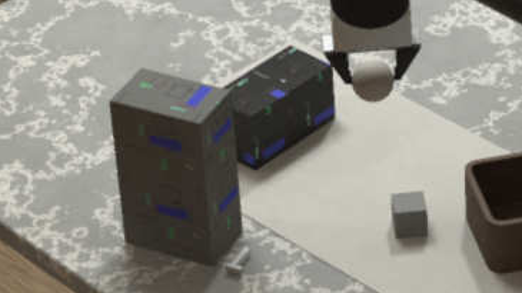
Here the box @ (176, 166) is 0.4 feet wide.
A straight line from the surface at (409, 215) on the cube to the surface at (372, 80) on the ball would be 0.9 feet long.
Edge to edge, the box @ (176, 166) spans 0.4 feet.
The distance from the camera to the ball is 9.1 feet.
